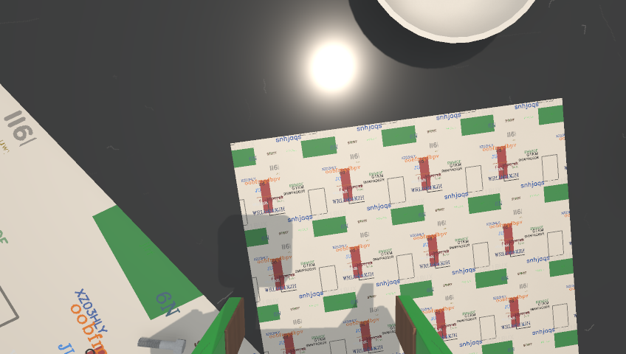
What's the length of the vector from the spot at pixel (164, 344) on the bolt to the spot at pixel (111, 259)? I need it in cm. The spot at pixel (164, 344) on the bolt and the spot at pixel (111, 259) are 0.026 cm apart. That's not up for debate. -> That 0.026 cm doesn't fit this picture. I'd estimate 6.3 cm.
